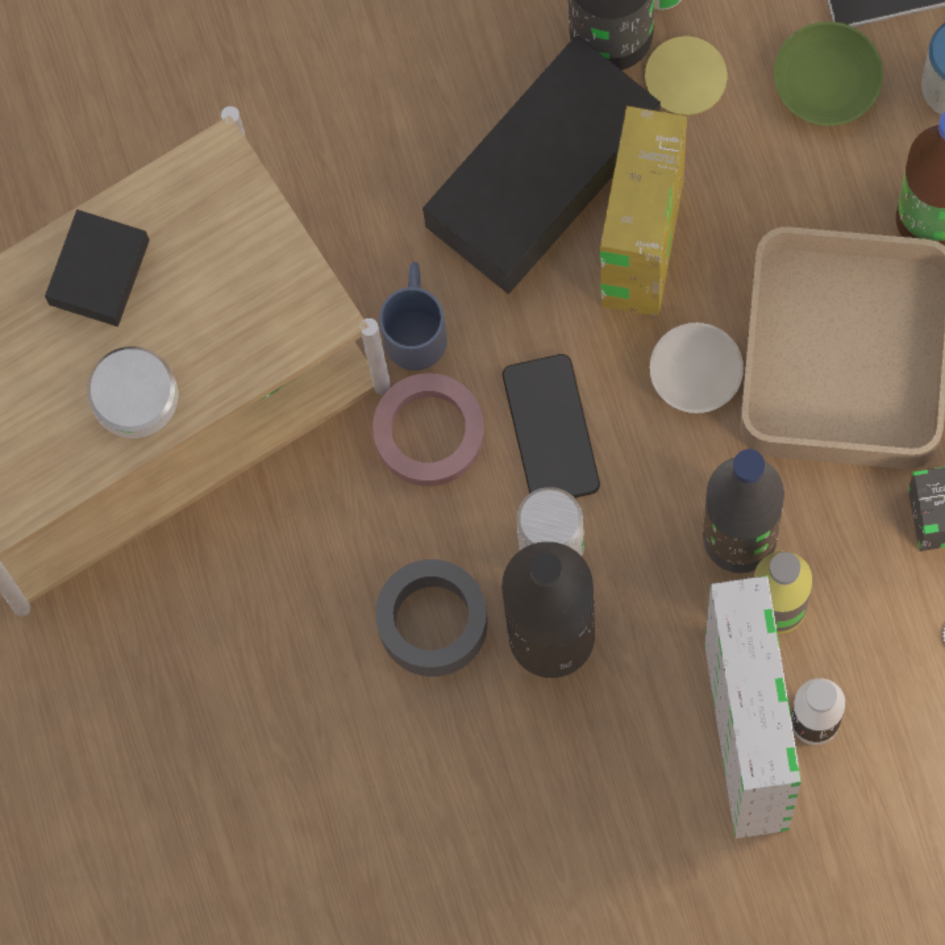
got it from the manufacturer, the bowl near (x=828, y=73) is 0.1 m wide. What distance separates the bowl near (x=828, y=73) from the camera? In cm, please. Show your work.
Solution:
Real size = 10.0 cm (as stated)
Endpoints: (774, 73), (882, 73)
Apparent size = 882 - 774 = 108 px
Focal length ≈ 4030 px
Depth = focal length × real size / apparent size = 4030 × 10.0 / 108 = 373.1 cm
